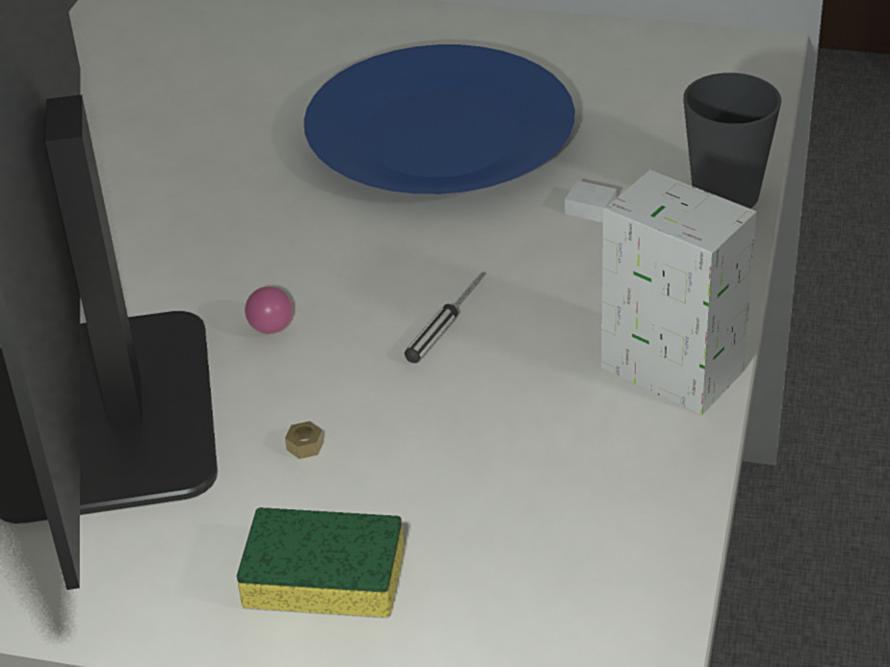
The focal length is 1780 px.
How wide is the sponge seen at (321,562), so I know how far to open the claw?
74 mm
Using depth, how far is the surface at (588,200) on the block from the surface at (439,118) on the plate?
210 mm
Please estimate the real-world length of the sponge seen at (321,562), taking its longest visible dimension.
110 mm
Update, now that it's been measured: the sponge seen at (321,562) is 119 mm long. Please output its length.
119 mm
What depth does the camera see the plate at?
1861 mm
